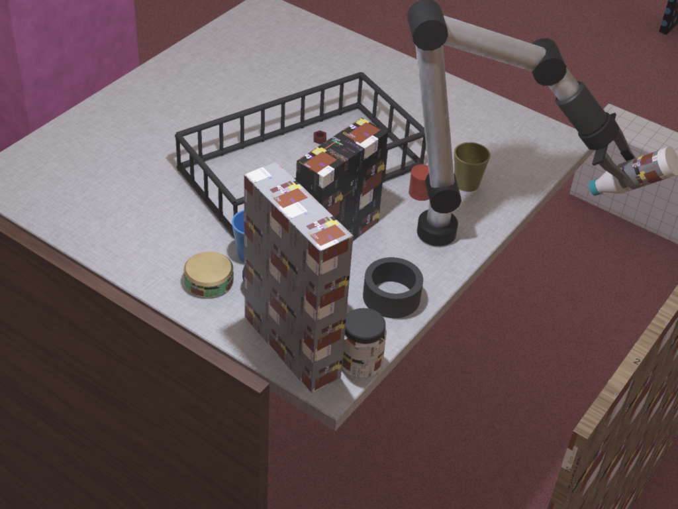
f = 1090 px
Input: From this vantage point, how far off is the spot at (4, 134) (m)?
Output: 3.07 m
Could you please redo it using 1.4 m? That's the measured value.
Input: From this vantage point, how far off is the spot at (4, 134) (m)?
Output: 1.4 m
